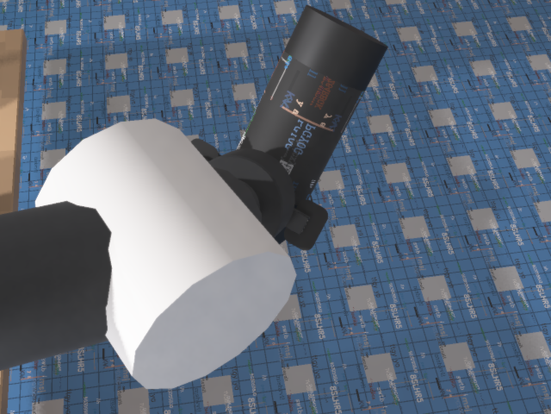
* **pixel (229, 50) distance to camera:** 225.2 centimeters.
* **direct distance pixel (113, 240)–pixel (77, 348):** 6.6 centimeters.
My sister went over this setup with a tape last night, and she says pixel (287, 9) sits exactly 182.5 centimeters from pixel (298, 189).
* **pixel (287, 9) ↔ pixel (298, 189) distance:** 182.5 centimeters.
